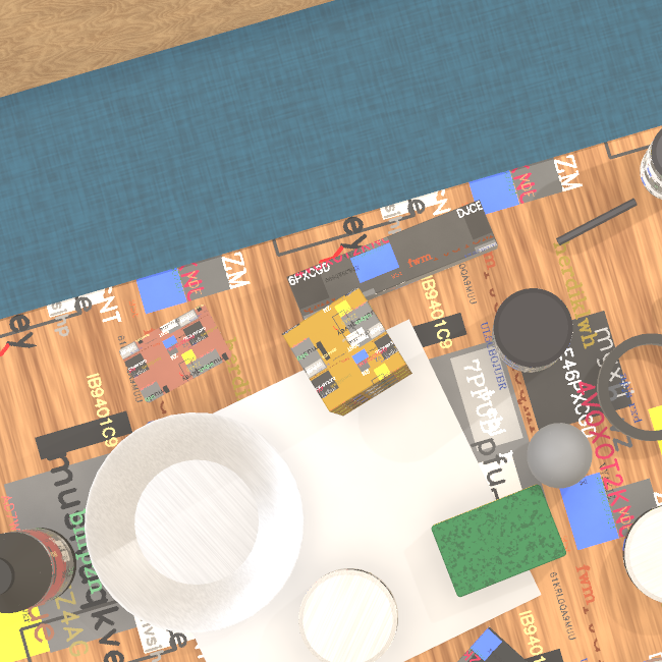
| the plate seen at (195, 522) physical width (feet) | 0.6 |
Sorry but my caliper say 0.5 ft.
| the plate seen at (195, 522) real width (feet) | 0.5 |
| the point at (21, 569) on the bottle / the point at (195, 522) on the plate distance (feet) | 0.5 |
